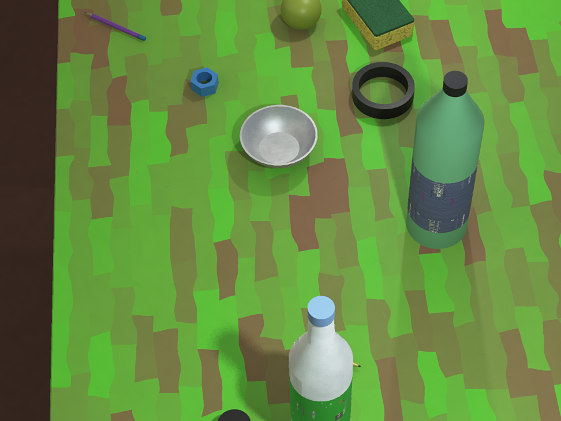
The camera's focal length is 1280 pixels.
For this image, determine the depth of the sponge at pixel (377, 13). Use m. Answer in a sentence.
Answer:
I'd estimate 2.03 m.
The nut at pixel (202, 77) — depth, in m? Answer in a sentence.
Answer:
It's roughly 2 m from the lens.
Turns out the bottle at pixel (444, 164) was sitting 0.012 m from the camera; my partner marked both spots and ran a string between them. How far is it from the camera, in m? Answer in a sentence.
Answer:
That 0.012 m doesn't fit this picture. I'd estimate 1.66 m.
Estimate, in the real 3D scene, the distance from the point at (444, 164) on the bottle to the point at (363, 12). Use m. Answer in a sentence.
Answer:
That's roughly 0.46 m.
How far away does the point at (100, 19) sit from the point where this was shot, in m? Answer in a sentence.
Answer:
I'd say 2.08 m.
